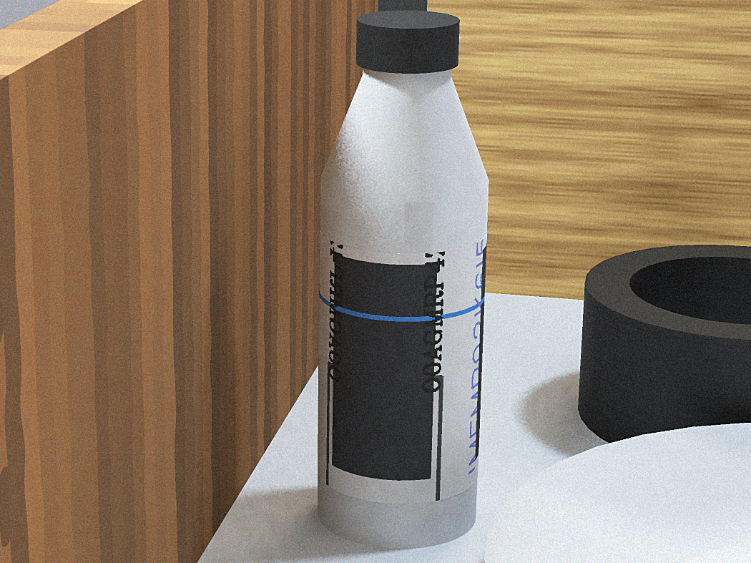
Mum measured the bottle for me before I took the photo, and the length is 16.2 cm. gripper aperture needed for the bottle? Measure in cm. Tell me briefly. 4.9 centimeters
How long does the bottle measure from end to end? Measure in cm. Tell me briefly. 16.2 centimeters end to end.
